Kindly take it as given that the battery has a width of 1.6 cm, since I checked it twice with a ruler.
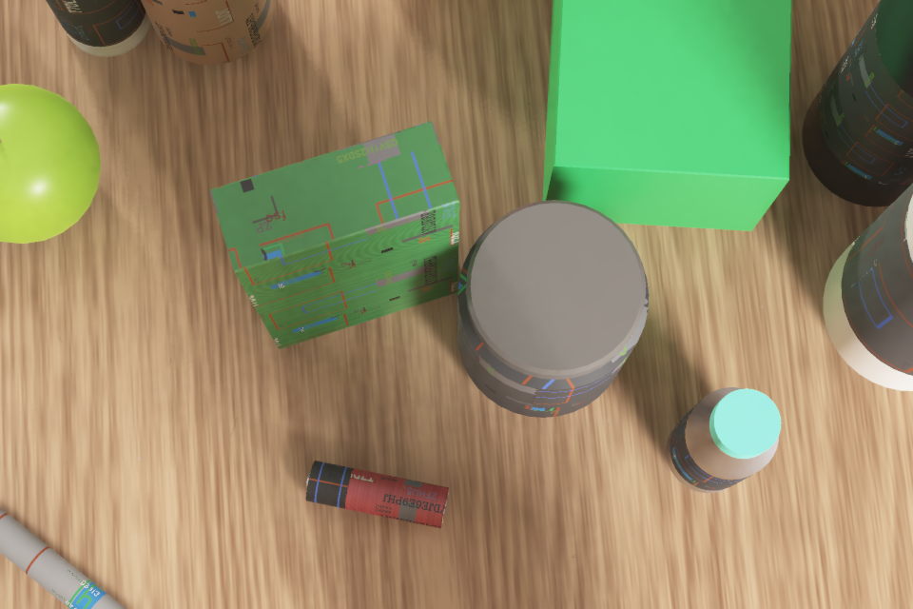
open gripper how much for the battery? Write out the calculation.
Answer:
True span ≈ 1.6 cm (your figure)
There's nothing to calculate: the width is 1.6 cm.
